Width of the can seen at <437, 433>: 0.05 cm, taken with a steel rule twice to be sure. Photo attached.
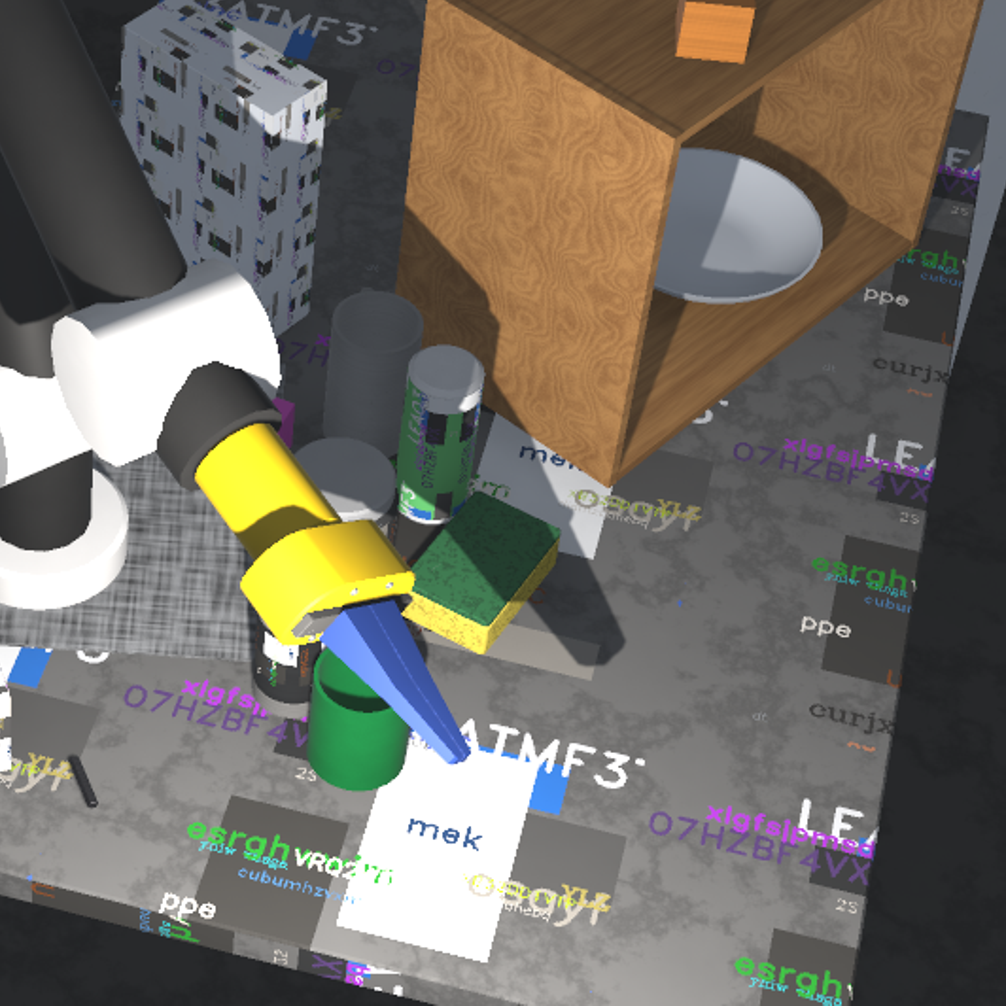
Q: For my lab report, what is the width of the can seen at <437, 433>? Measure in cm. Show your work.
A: 0.05 cm can't be right, so I'll go by the picture.
Depth ~ 206.8 cm
Edges: (401, 429), (476, 440)
Span in the image = sqrt((476 - 401)**2 + (440 - 429)**2) = 76 px
Focal length ~ 2980 px
True span = depth * span in the image / focal length = 206.8 * 76 / 2980 = 5.3 cm
